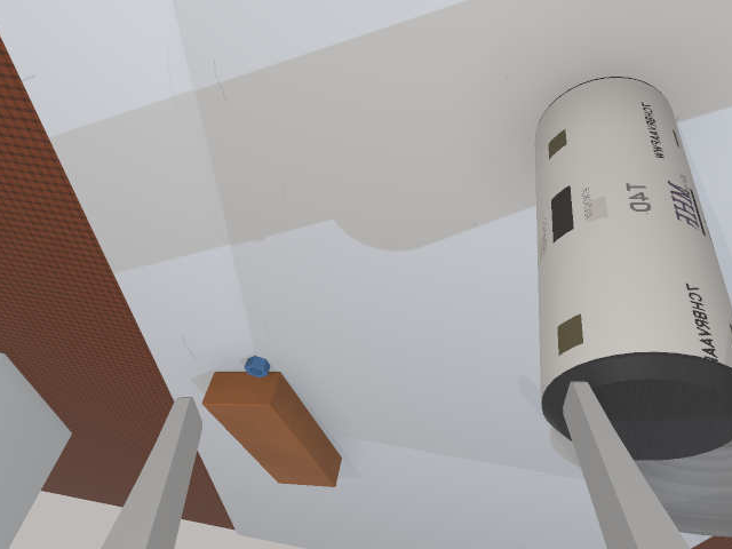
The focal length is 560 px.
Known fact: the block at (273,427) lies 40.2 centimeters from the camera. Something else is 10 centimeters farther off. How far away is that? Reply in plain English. That comes to 50.2 centimeters.
